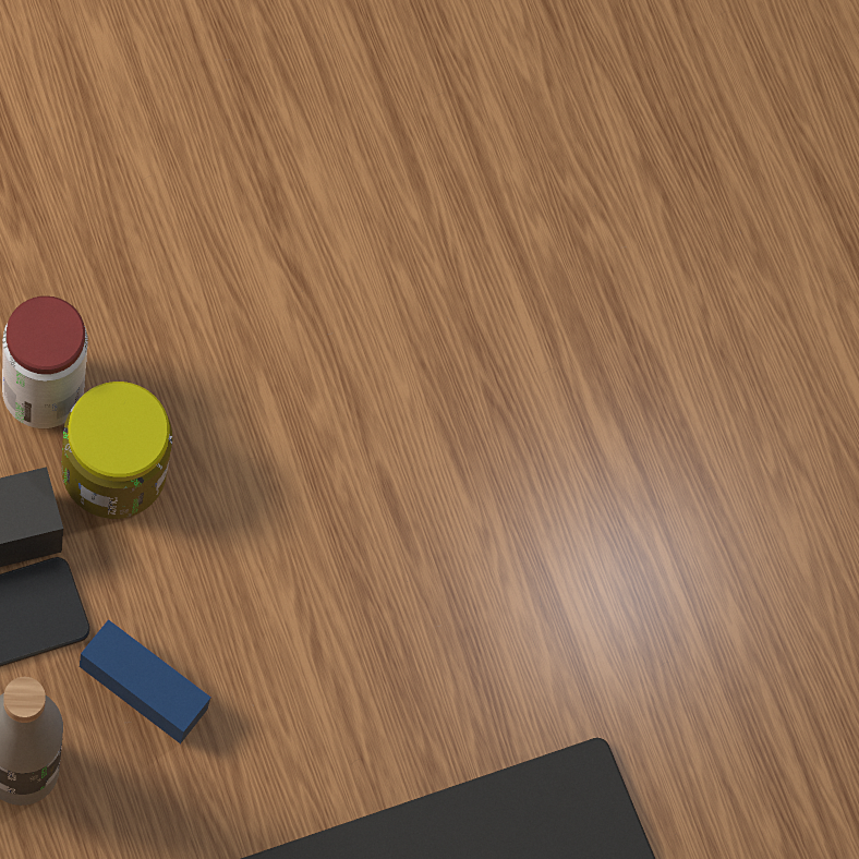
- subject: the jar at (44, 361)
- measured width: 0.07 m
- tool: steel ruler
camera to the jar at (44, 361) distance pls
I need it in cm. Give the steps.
Actual size = 7.0 cm (given)
Edge pixels: (2, 361), (85, 361)
Size in pixels = 85 - 2 = 83 px
Focal length ≈ 3030 px
Depth = focal length * actual size / size in pixels = 3030 * 7.0 / 83 = 255.5 cm
